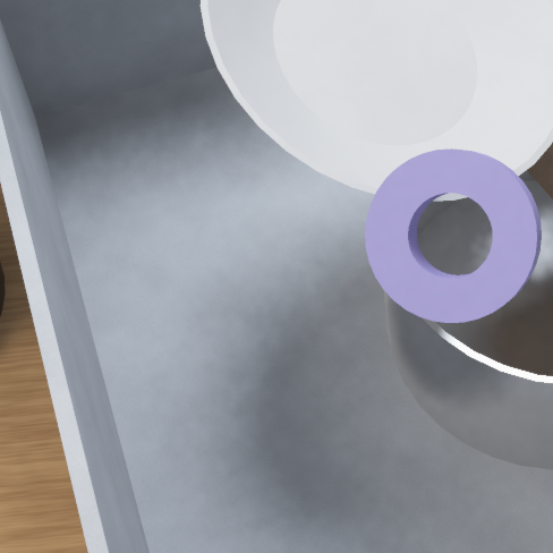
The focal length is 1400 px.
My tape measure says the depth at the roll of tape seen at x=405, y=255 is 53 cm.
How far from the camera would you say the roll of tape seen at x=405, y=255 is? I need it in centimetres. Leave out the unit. 53
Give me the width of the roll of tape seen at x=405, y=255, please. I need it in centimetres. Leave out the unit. 6.7
